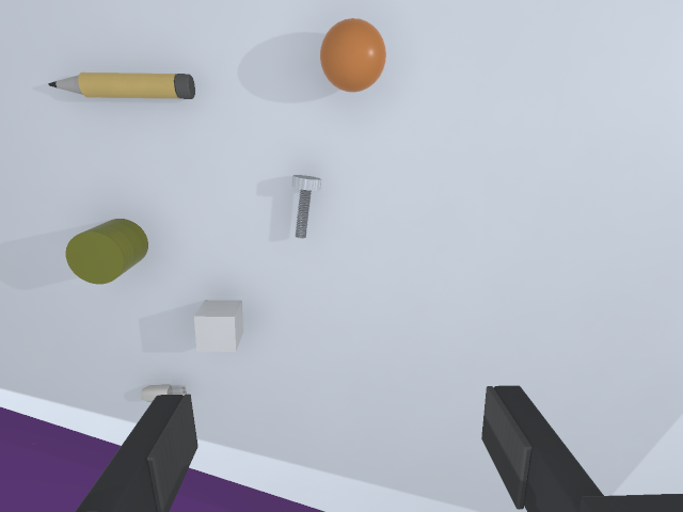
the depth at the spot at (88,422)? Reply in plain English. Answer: About 40 cm.
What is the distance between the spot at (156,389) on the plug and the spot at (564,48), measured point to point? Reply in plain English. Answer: Straight line: 47 cm.
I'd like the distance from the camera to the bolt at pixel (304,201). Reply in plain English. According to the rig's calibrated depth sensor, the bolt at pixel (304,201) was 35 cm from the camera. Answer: It's 35 cm, as stated.
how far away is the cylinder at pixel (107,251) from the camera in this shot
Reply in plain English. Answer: 32 cm from the camera.
